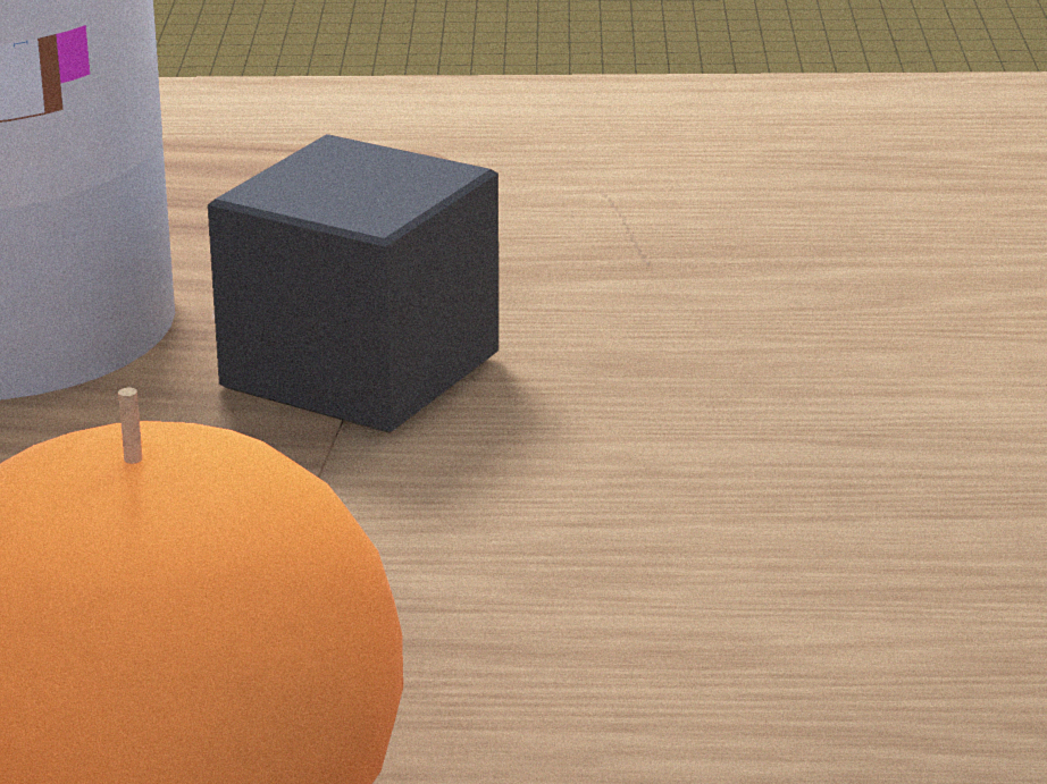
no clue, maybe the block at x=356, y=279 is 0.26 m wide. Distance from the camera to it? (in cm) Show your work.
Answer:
Real size ≈ 5.7 cm
Edges: (212, 284), (498, 282)
Size in the image = √((498 − 212)² + (284 − 282)²) = 286 px
Focal length ≈ 2600 px
Depth = focal length × real size ÷ size in the image = 2600 × 5.7 ÷ 286 = 51.8 cm
